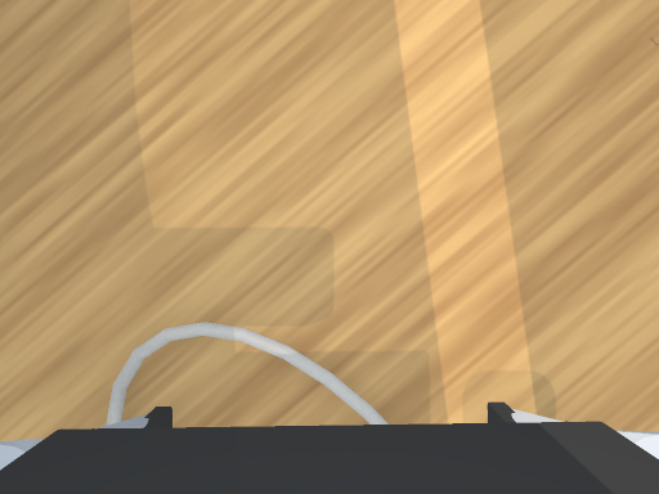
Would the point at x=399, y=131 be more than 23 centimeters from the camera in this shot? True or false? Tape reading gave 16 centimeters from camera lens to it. False.
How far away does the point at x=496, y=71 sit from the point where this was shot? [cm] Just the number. 16
